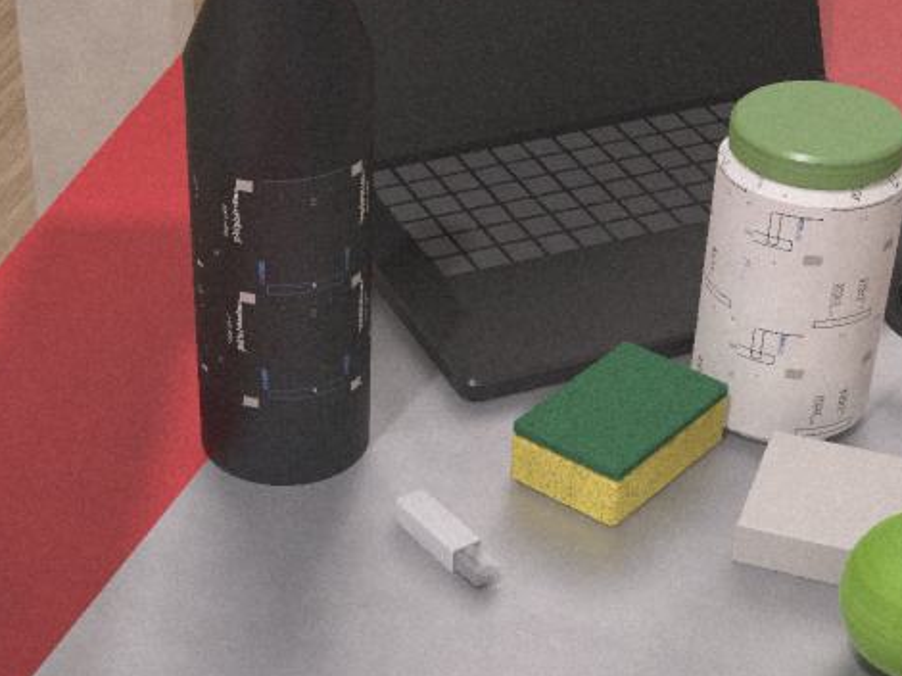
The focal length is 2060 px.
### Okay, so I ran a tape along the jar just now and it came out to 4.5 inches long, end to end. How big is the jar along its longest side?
4.5 inches

